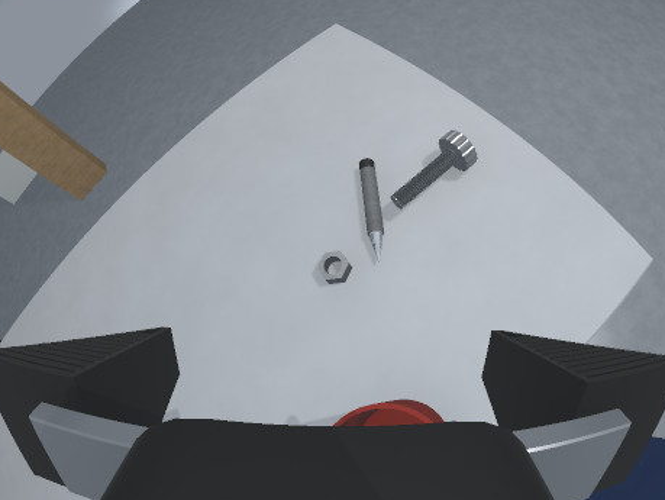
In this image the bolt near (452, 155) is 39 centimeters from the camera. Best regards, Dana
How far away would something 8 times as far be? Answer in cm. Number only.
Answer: 312
